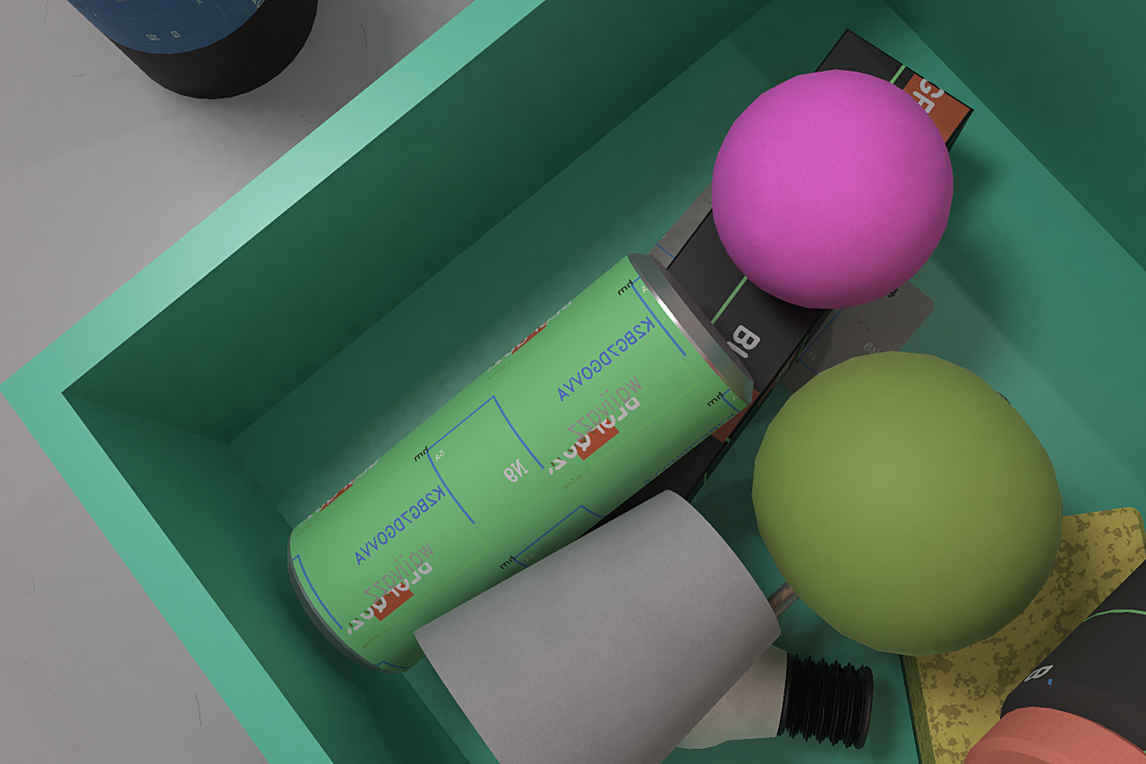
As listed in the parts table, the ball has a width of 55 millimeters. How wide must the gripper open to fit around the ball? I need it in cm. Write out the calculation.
Actual size = 5.5 cm (as stated)
No estimate is needed, so the answer is 5.5 cm.
